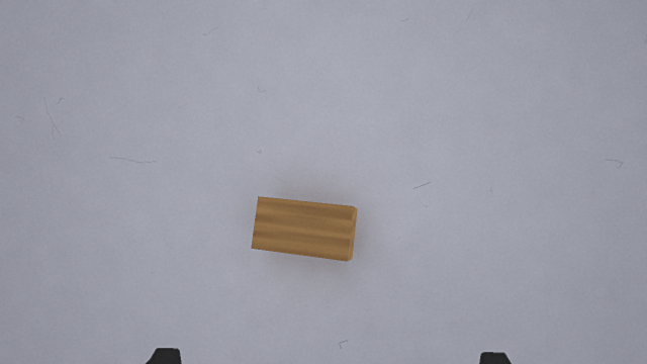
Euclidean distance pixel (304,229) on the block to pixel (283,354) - 0.08 metres
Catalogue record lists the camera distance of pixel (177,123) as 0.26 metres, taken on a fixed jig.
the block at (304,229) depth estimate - 0.21 metres
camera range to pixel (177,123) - 0.26 metres
